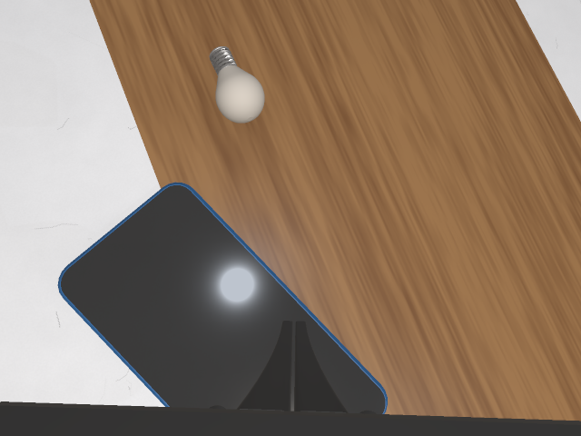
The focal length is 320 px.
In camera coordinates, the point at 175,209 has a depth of 16 cm.
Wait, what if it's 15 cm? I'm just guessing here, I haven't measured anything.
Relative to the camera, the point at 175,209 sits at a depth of 16 cm.
